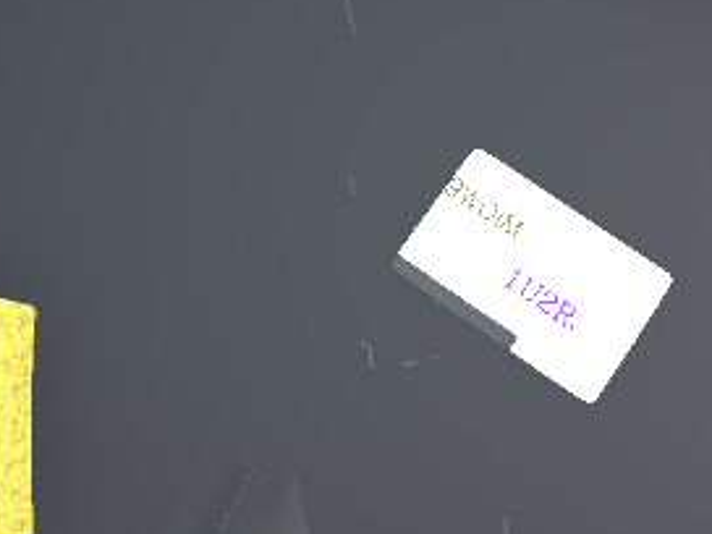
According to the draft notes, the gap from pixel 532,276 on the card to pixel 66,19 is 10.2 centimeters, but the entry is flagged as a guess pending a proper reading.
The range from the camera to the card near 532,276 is 24.8 centimeters.
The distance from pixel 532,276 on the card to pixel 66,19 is 23.6 centimeters.
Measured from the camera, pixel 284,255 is 26.8 centimeters away.
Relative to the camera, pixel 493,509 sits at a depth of 23.8 centimeters.
